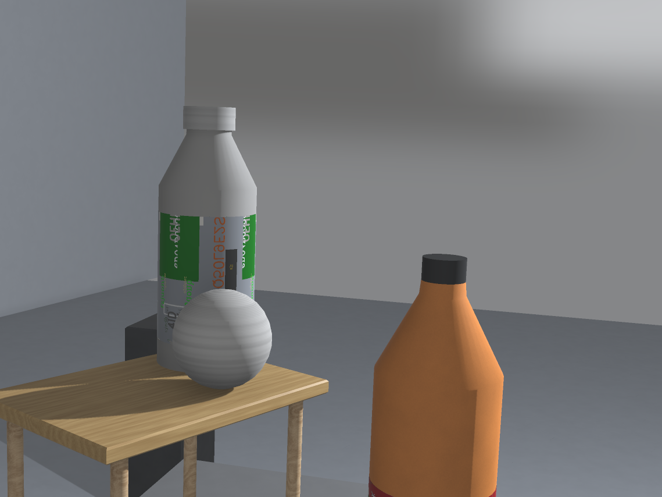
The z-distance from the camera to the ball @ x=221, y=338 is 45 cm.
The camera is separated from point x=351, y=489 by 97.7 cm.
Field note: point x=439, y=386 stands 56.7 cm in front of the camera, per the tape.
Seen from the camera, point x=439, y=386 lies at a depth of 56.7 cm.
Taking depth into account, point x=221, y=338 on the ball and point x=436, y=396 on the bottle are 17.6 cm apart.
